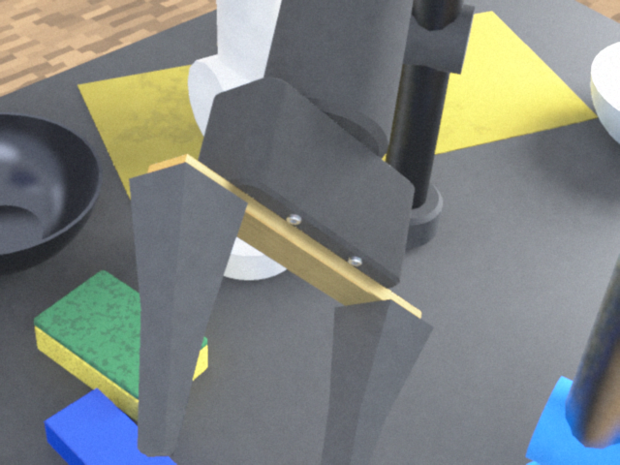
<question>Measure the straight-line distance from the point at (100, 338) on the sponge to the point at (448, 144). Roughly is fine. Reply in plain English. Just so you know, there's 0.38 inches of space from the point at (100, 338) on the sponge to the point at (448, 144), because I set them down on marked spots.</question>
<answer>I think there's been a mix-up: it looks like 16 inches, not 0.38 inches.</answer>
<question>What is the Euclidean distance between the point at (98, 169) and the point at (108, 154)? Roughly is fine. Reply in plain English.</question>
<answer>Straight line: 5 inches.</answer>
